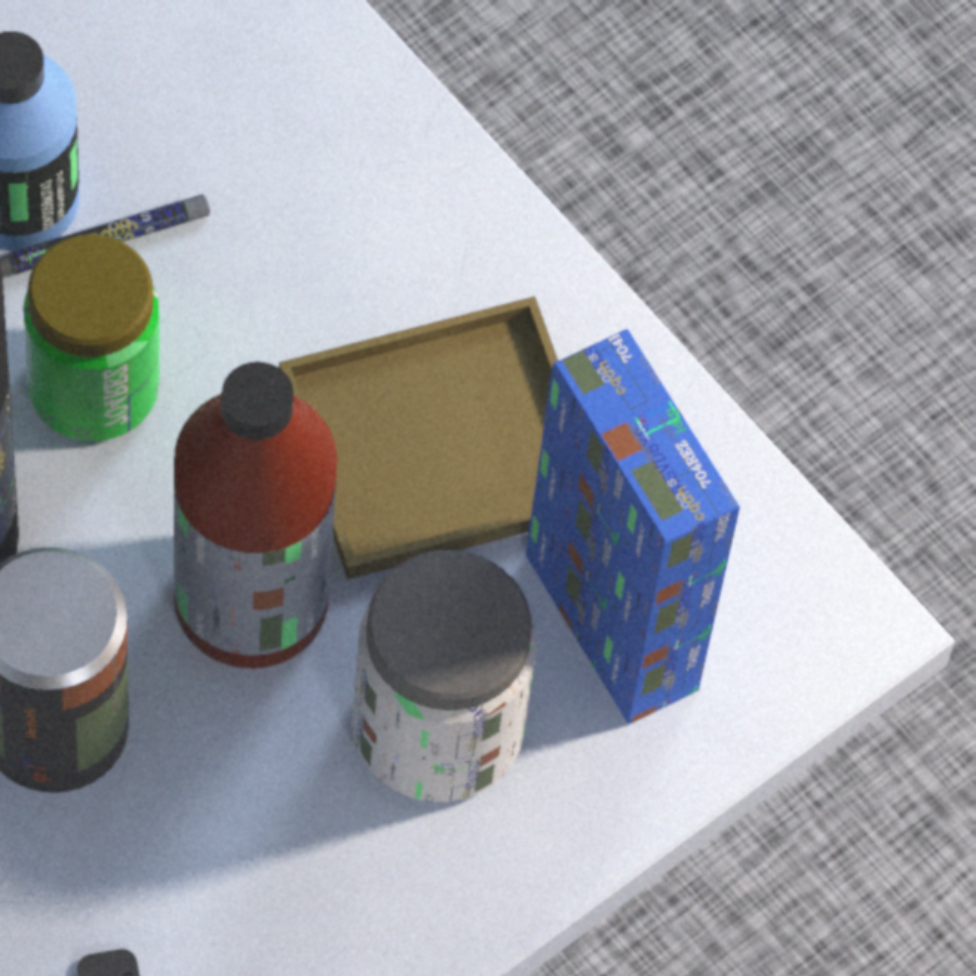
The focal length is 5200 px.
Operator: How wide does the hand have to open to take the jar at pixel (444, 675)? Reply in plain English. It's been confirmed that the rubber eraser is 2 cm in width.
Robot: It measures about 7 cm.
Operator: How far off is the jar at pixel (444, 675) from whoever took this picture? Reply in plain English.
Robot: The camera is 219 cm from the jar at pixel (444, 675).
